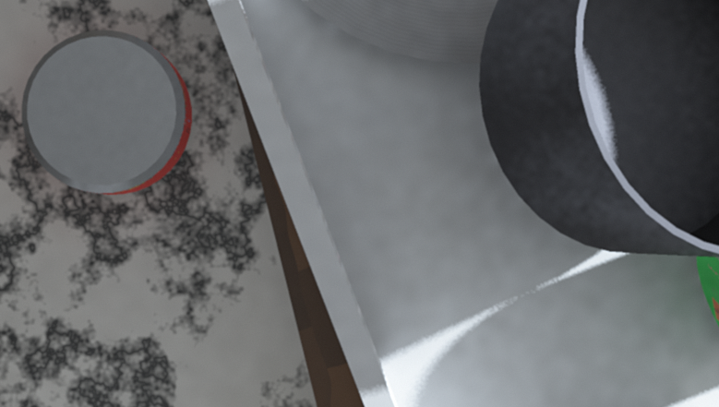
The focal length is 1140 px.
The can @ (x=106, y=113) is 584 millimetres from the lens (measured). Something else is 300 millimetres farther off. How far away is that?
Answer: 884 millimetres
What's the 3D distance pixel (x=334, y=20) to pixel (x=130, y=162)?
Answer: approx. 130 millimetres
